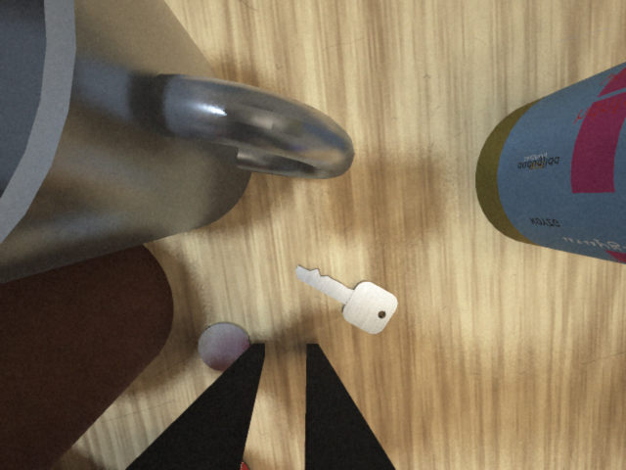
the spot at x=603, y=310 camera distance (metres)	0.137
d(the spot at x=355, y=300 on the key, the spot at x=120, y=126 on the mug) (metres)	0.114
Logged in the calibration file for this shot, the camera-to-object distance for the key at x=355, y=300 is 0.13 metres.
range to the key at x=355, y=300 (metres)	0.13
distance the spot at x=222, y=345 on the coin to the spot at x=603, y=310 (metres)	0.192
